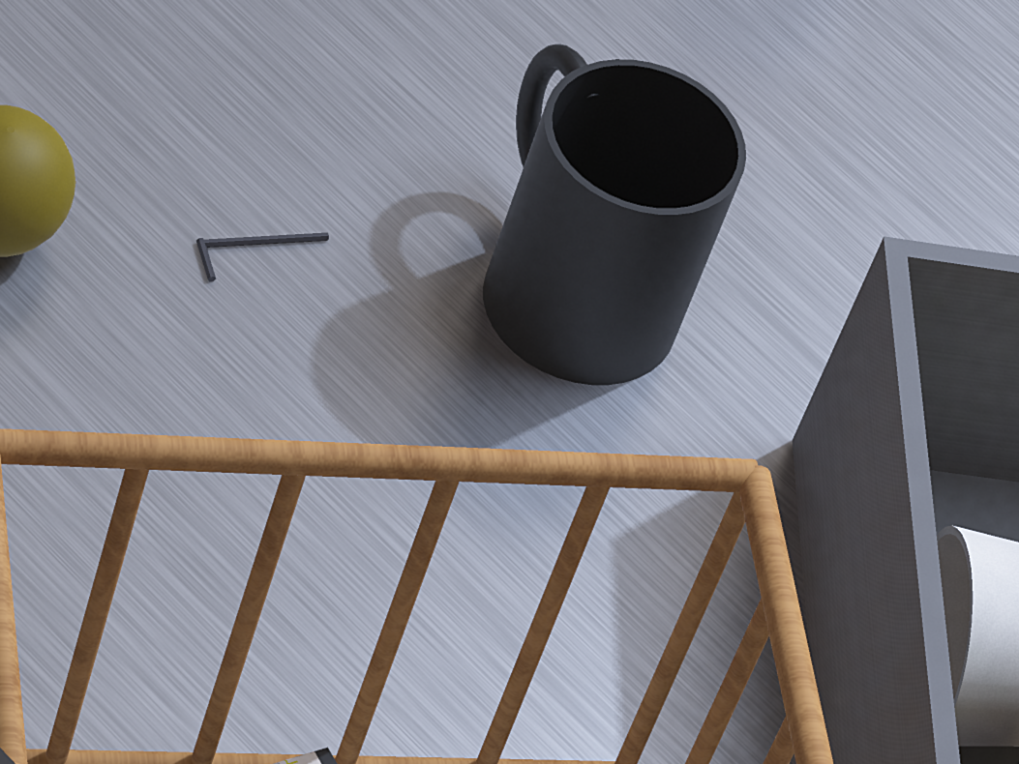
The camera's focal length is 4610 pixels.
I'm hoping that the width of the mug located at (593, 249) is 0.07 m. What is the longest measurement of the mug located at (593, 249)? 0.13 m
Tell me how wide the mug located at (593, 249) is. 0.08 m
